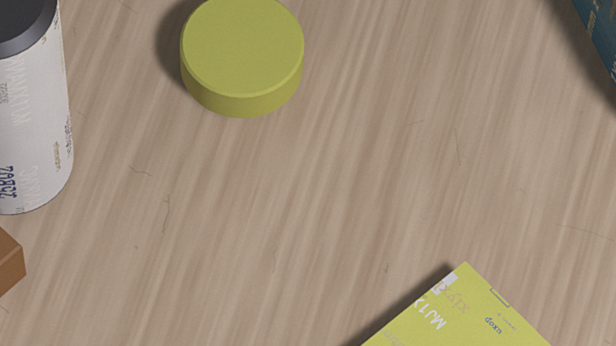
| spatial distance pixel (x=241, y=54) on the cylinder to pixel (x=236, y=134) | 3.4cm |
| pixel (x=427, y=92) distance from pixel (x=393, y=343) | 12.5cm |
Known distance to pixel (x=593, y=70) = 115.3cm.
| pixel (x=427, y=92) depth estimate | 114.5cm |
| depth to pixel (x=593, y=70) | 115.3cm |
